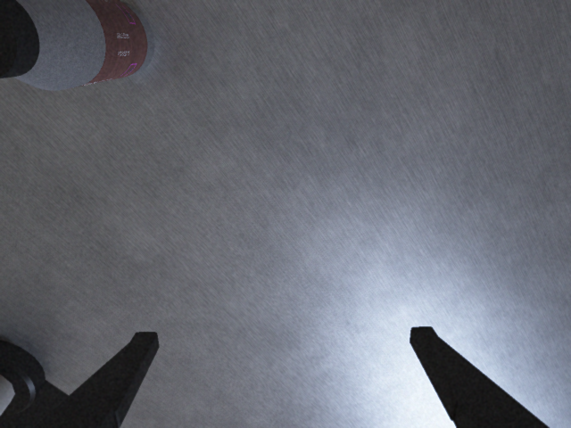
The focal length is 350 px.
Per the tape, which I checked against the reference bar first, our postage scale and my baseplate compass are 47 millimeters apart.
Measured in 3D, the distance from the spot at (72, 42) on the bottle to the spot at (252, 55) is 120 millimeters.
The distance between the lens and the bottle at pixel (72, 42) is 146 millimeters.
